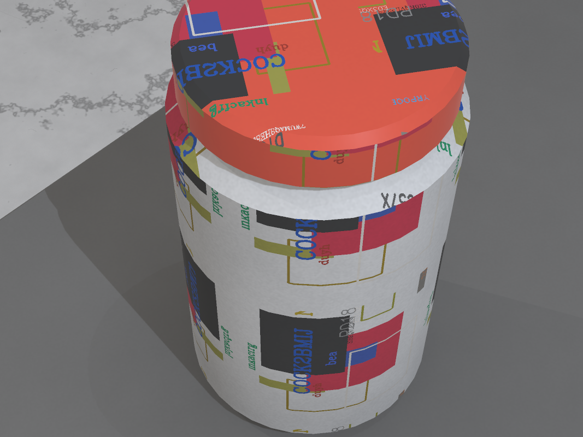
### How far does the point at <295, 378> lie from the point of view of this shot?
265 mm

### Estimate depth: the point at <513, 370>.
308 mm

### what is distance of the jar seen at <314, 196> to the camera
213 mm

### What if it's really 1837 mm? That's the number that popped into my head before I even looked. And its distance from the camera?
213 mm

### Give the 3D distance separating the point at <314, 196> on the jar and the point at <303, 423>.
93 mm

